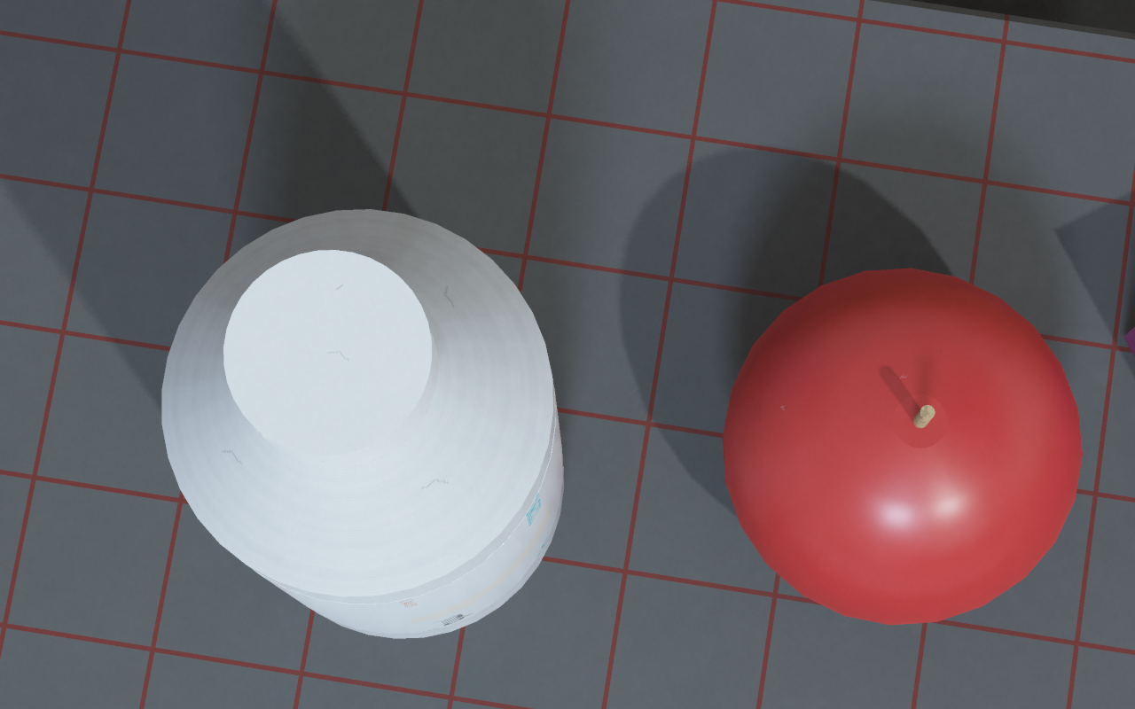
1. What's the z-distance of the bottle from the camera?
About 36.2 cm.
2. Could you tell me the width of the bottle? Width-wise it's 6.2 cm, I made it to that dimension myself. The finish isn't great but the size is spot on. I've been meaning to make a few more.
6.2 cm.
